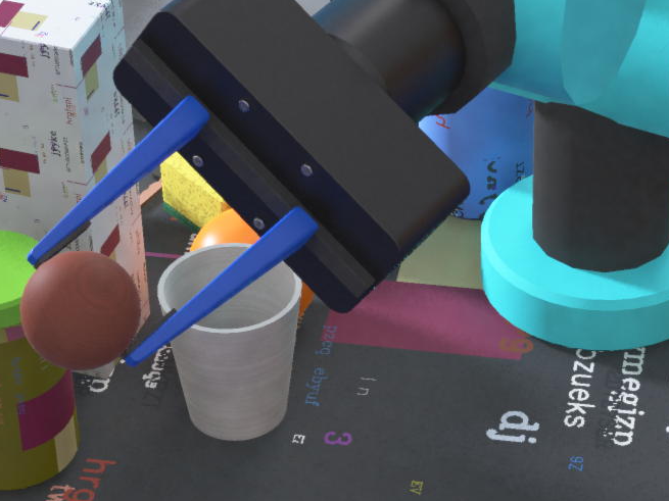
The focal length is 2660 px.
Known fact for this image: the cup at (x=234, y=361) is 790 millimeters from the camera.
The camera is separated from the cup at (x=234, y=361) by 790 millimeters.
